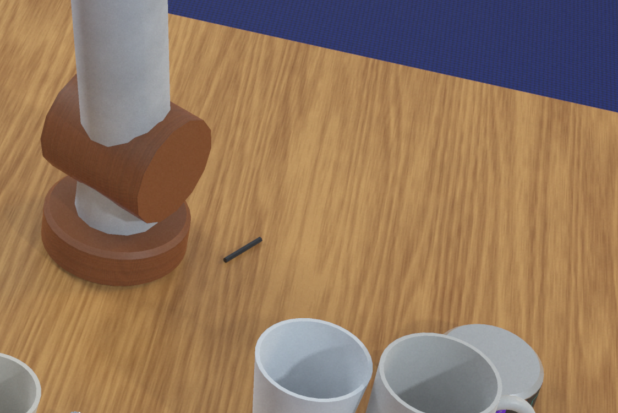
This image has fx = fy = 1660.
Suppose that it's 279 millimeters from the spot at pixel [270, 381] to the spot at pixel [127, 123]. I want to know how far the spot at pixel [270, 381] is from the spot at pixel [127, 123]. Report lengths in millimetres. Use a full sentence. The spot at pixel [270, 381] and the spot at pixel [127, 123] are 279 millimeters apart.
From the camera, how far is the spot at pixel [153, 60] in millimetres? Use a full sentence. Measured from the camera, the spot at pixel [153, 60] is 1394 millimeters away.
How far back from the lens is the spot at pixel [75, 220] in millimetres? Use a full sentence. Relative to the camera, the spot at pixel [75, 220] sits at a depth of 1527 millimeters.
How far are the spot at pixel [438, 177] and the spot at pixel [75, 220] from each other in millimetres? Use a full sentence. A string stretched from the spot at pixel [438, 177] to the spot at pixel [75, 220] would measure 417 millimeters.
